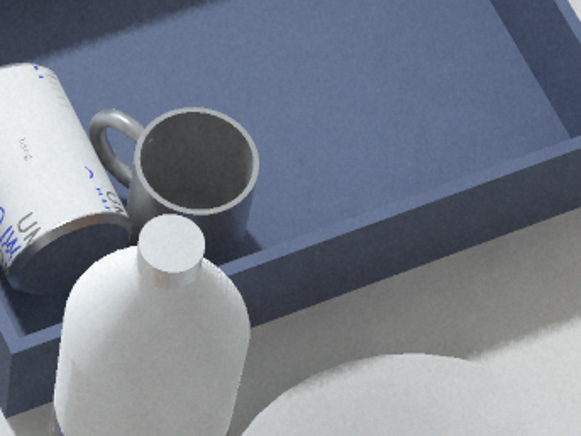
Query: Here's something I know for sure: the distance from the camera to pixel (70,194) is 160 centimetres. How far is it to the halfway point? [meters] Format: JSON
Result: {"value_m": 0.8}
